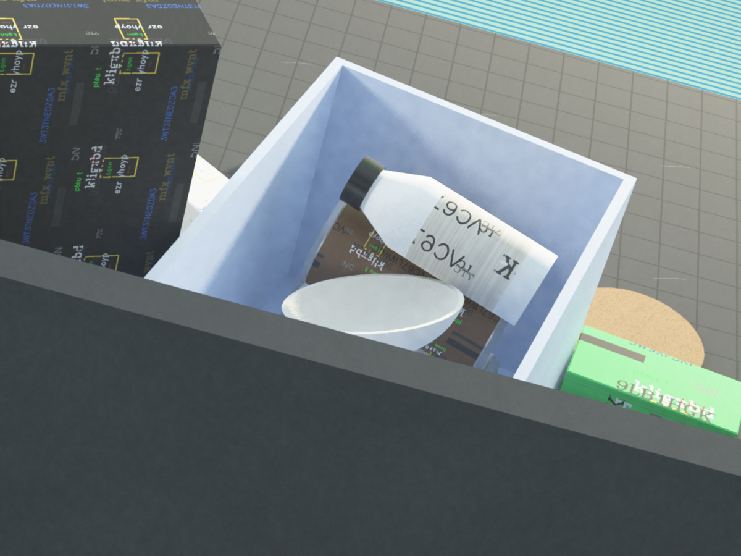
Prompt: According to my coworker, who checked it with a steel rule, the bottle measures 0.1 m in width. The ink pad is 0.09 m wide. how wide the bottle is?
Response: 0.1 m.

